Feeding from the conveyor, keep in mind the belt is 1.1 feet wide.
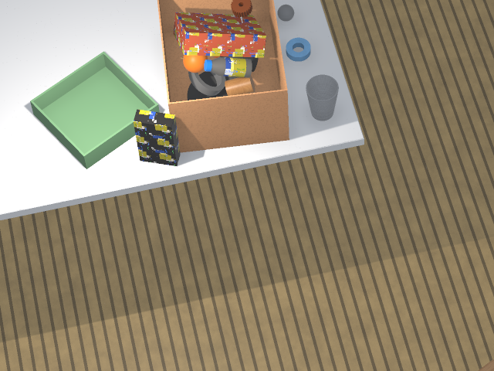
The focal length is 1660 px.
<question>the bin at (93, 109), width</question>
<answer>0.8 feet</answer>
